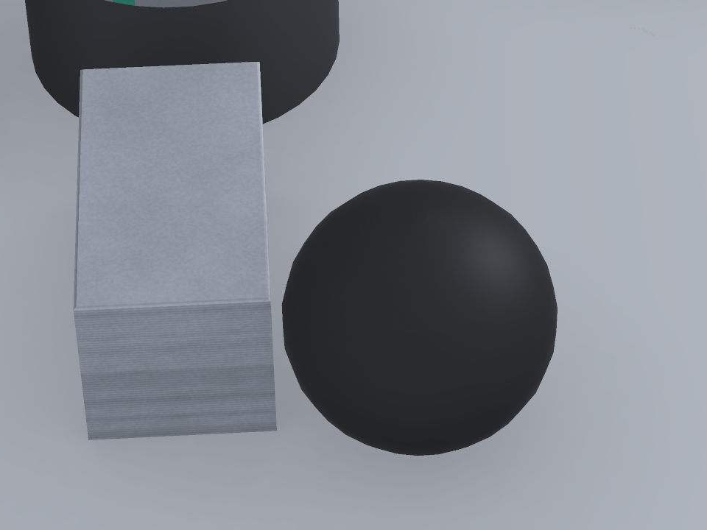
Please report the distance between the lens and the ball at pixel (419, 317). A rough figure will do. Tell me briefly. Somewhere near 54 cm.
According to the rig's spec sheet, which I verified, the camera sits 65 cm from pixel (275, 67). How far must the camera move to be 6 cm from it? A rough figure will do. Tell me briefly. Going by the figure you gave, it's 59 cm.
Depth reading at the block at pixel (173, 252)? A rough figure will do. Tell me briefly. The camera is 57 cm from the block at pixel (173, 252).
